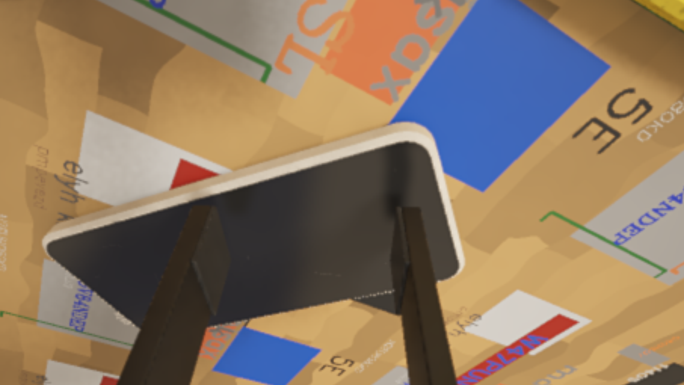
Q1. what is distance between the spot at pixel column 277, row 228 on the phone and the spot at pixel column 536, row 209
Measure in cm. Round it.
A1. 9 cm

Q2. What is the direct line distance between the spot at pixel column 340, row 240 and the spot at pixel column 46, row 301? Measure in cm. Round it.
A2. 14 cm

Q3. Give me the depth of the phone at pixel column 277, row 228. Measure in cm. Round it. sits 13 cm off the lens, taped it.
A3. 13 cm

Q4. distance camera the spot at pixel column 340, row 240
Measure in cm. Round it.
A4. 13 cm

